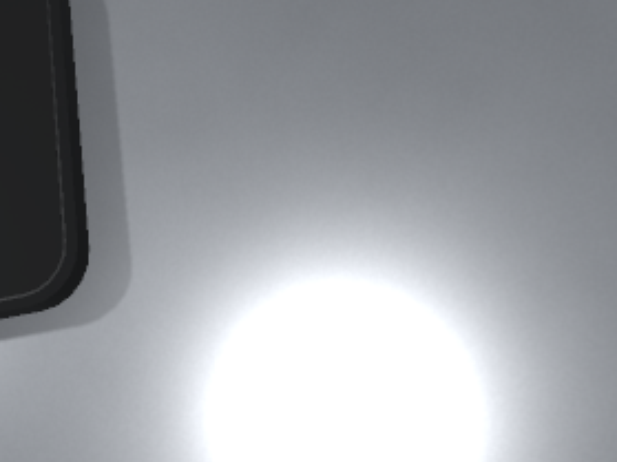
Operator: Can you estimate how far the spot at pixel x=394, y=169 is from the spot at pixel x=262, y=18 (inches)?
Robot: The distance is about 1.6 in.
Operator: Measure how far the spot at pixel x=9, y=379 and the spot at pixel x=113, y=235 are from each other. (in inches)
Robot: It's about 1.2 in.
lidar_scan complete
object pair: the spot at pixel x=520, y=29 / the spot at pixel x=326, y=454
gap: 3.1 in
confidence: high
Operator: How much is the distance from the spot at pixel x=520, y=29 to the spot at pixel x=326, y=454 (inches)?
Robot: The answer is 3.1 in.
